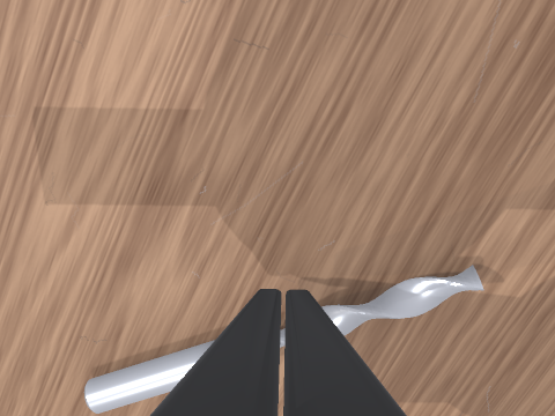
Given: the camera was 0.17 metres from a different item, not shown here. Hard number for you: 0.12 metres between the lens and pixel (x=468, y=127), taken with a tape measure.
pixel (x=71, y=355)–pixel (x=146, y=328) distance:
0.017 metres.
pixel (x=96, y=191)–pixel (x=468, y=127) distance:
0.068 metres.
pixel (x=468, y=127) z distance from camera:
0.12 metres.
